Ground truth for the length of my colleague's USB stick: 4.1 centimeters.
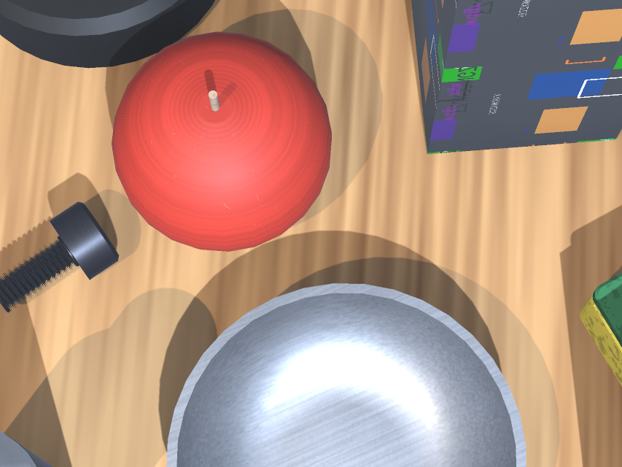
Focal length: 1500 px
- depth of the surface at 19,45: 50 centimeters.
